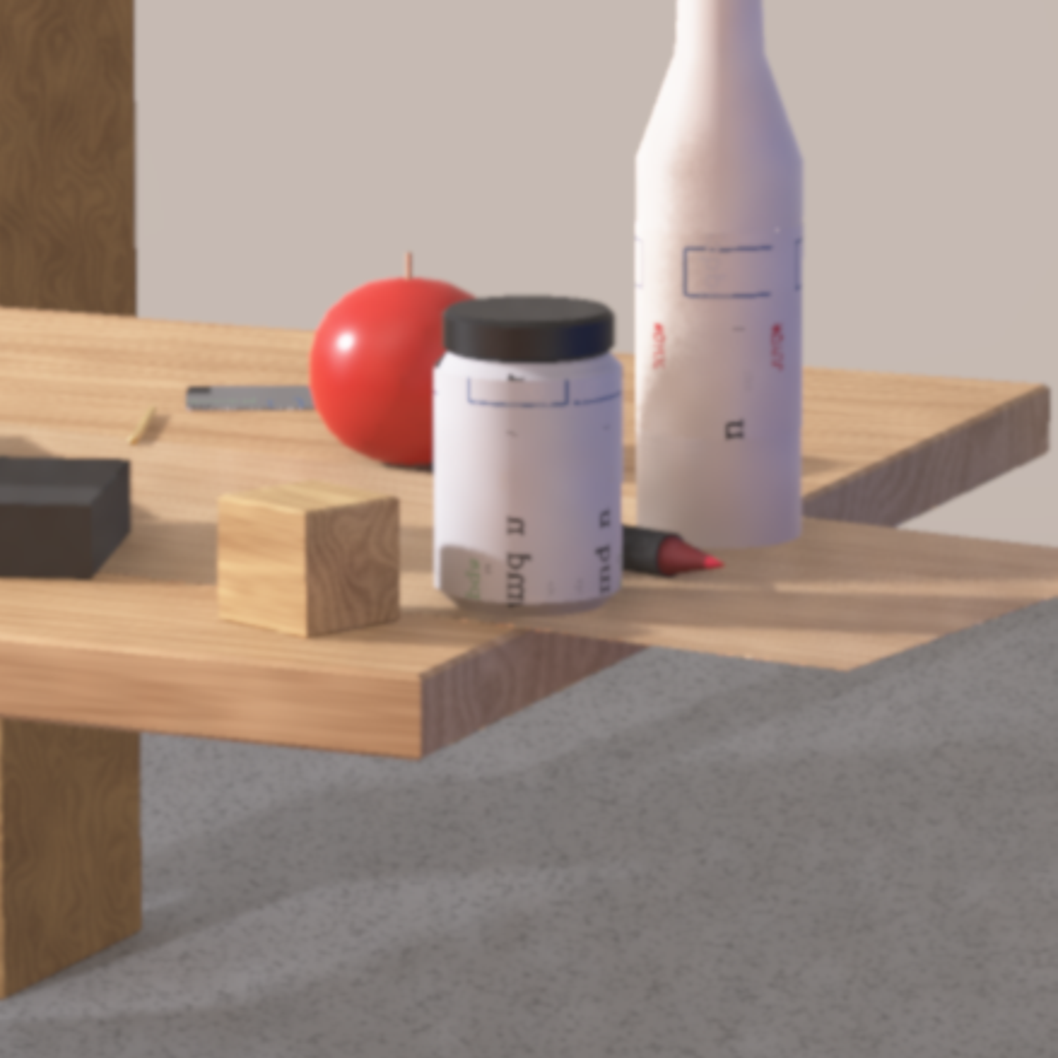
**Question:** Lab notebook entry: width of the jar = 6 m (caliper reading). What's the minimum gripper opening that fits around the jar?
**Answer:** About 6 cm, going by the photo. Is 6 m a typo?

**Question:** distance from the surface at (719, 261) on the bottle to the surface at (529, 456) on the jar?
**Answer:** 15 cm.

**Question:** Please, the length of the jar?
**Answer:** 11 cm.

